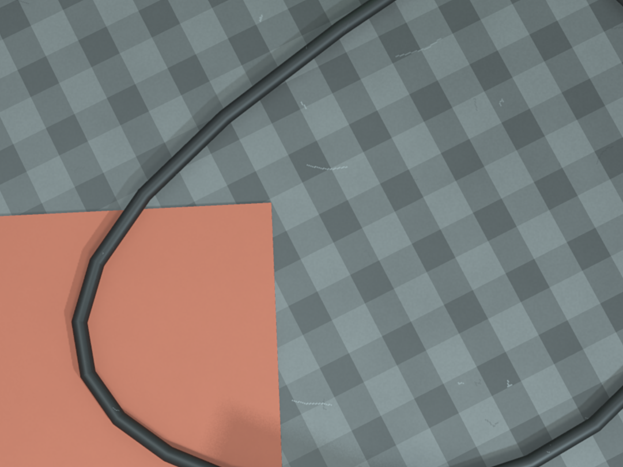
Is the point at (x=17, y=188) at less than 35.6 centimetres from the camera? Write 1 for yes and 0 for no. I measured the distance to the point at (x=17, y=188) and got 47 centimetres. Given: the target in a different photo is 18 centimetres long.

0.

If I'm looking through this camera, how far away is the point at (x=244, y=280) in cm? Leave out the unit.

46.2

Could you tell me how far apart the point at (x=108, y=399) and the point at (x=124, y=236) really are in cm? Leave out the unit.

4.9

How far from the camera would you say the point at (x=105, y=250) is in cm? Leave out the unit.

46

